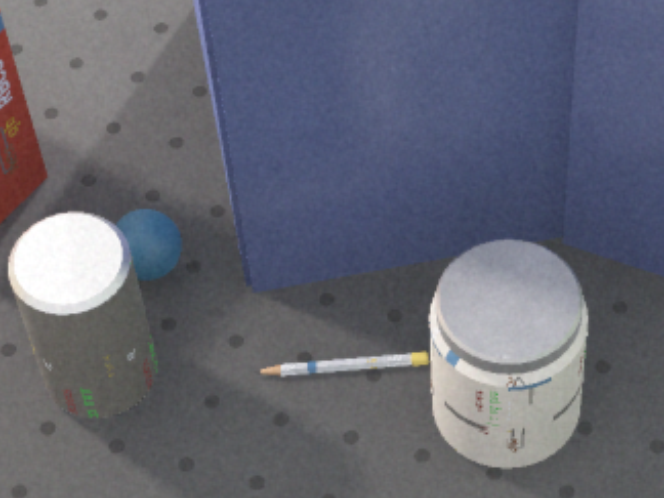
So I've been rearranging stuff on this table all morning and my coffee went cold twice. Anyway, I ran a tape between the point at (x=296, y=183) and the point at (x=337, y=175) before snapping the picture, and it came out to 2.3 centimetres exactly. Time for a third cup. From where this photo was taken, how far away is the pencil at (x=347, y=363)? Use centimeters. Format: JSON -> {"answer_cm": 119.2}
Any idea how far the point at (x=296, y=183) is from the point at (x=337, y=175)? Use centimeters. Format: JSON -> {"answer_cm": 2.3}
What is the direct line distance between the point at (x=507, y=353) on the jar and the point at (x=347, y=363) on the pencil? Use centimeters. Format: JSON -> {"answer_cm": 15.2}
